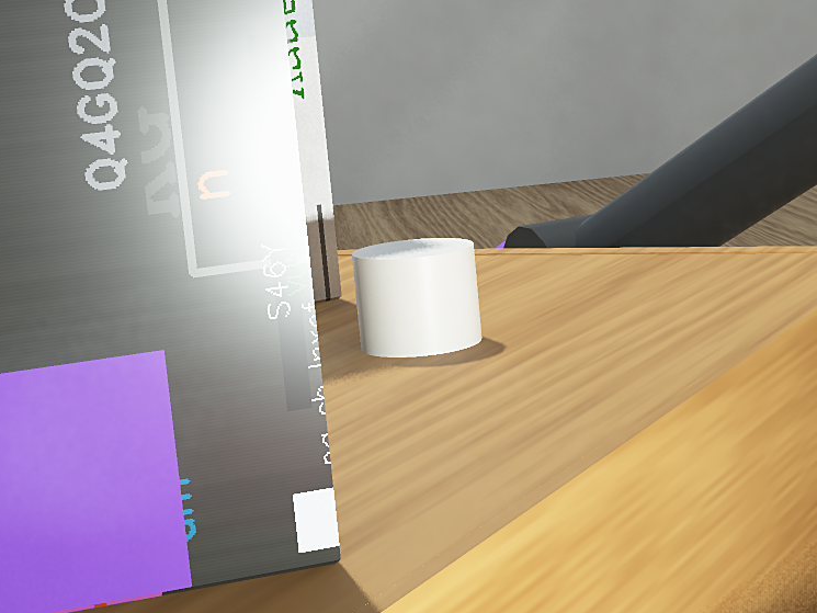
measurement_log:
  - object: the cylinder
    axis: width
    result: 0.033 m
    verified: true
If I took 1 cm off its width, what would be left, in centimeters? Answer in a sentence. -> That comes to 2.3 cm.
